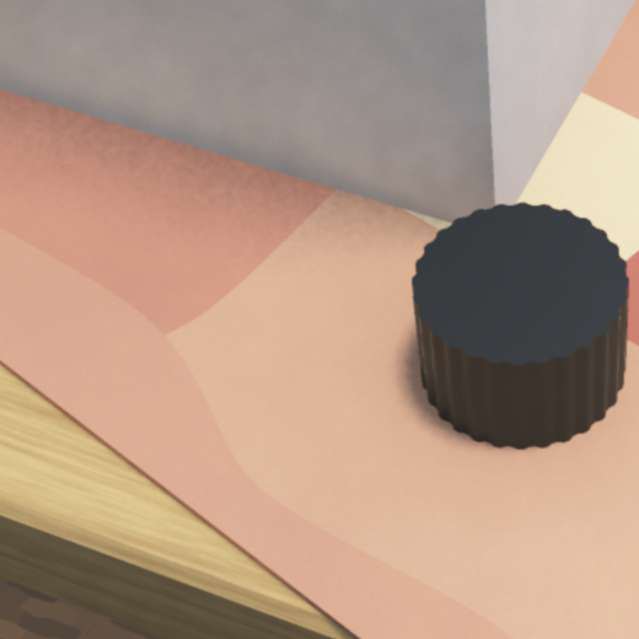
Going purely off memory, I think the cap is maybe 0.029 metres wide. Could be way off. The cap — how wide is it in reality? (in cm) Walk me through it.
Depth ~ 28.6 cm
Endpoints: (415, 326), (627, 326)
Size in the image = 627 - 415 = 212 px
Focal length ~ 1750 px
Actual size = depth * size in the image / focal length = 28.6 * 212 / 1750 = 3.5 cm
